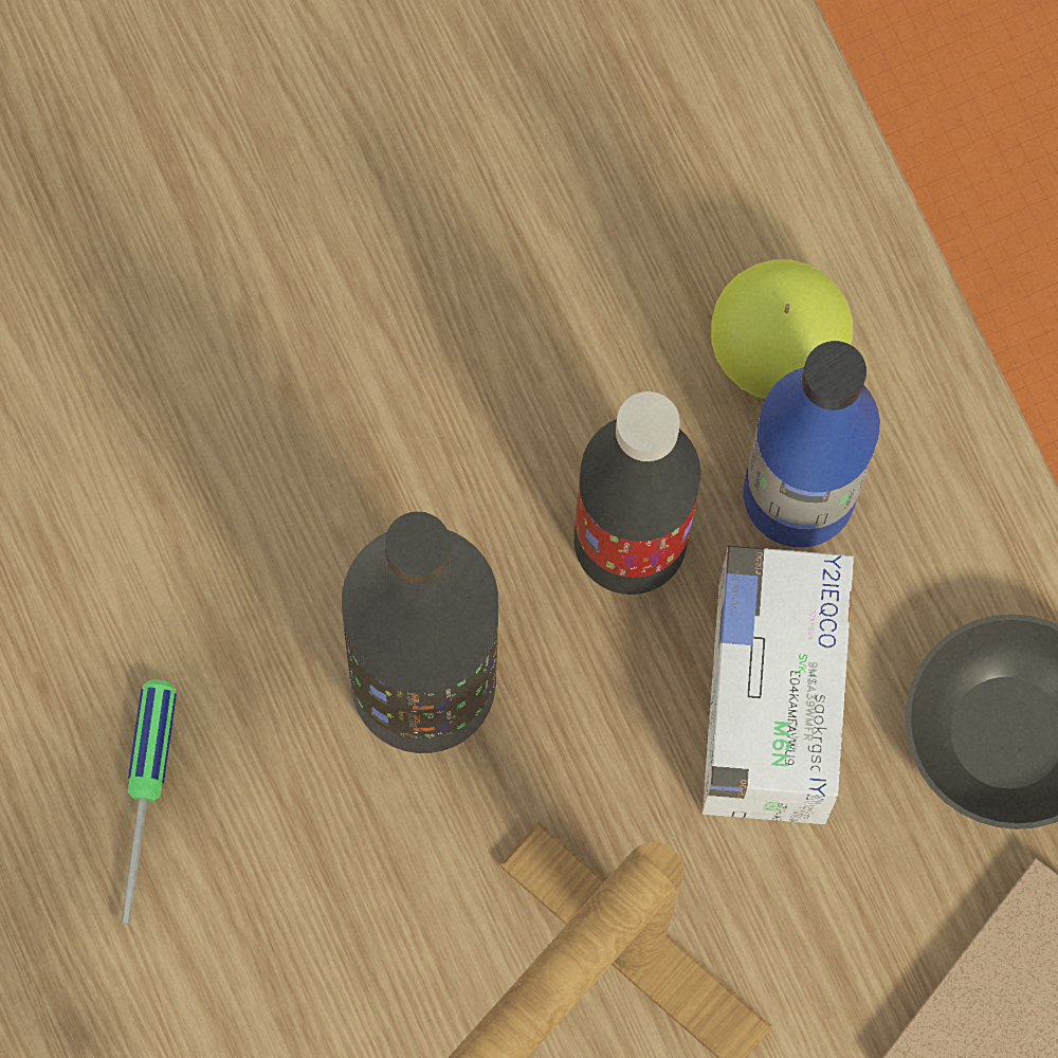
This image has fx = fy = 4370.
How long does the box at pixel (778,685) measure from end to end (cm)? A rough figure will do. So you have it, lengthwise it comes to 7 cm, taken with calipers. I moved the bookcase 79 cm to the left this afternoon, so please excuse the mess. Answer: 7
